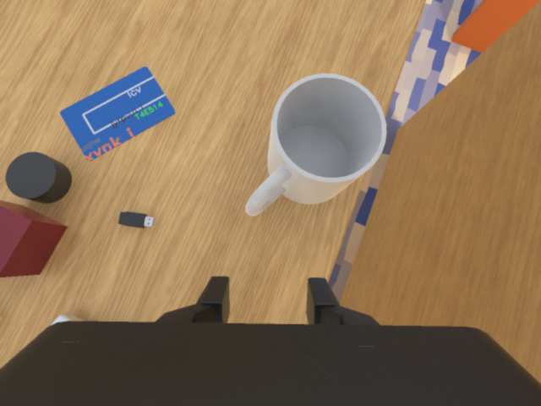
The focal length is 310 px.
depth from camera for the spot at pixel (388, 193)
~102.8cm.

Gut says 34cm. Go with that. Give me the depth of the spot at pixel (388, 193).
~102.8cm.

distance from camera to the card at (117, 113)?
~27.7cm.

